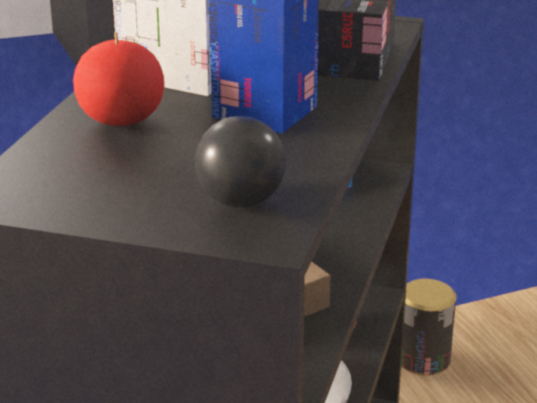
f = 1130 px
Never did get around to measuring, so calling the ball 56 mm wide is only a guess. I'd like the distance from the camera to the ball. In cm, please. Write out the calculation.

Actual size ≈ 6.5 cm
Opposite edges: (208, 129), (272, 193)
Apparent size = √((272 - 208)² + (193 - 129)²) = 91 px
Distance from the camera = focal length × actual size / apparent size = 1130 × 6.5 / 91 = 80.7 cm
